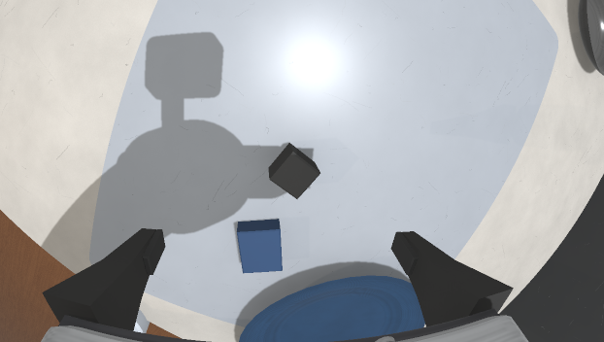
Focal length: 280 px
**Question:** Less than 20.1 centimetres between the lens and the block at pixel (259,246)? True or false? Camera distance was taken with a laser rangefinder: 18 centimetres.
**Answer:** true

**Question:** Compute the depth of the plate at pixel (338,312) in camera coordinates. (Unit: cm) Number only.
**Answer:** 23.2

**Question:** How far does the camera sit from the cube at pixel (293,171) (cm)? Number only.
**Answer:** 15.8

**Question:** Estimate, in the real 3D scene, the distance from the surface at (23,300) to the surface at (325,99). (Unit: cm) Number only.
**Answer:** 191.5

